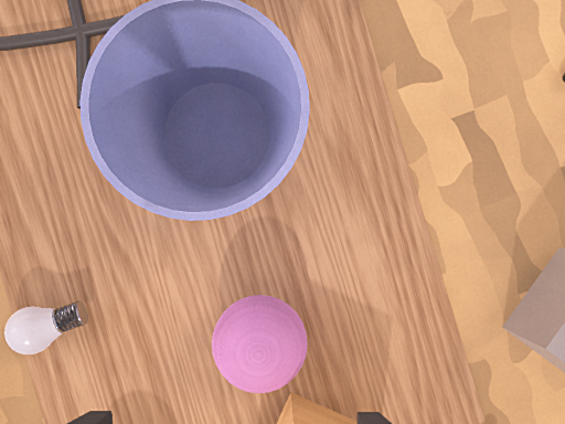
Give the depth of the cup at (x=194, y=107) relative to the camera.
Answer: Approximately 267 millimeters.
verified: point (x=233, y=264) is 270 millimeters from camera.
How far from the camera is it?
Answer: It's 270 millimeters away.
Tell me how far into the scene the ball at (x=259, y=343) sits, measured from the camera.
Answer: Depth: 228 millimeters.
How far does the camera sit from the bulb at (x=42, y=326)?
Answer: It's 250 millimeters away.
